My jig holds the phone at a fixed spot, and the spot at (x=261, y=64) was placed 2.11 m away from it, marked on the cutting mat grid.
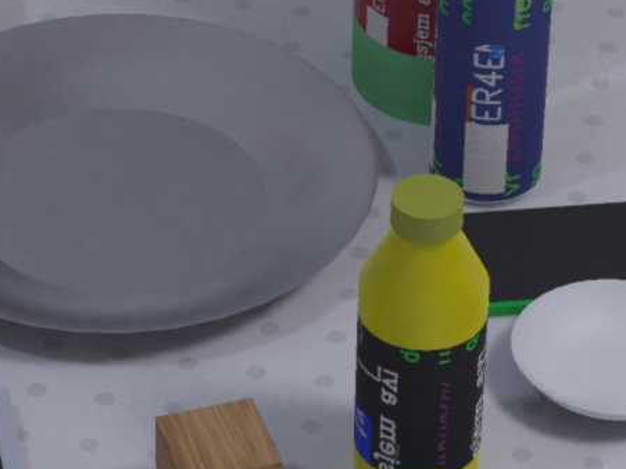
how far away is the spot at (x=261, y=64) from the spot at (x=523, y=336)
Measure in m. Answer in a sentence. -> The direct distance between the spot at (x=523, y=336) and the spot at (x=261, y=64) works out to 0.27 m.
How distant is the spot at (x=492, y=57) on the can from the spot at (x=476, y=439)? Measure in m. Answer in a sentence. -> A straight line from the spot at (x=492, y=57) on the can to the spot at (x=476, y=439) would be 0.23 m long.
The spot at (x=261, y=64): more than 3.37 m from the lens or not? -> No.
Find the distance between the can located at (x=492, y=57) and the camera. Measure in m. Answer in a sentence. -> The can located at (x=492, y=57) has a depth from the camera of 1.98 m.
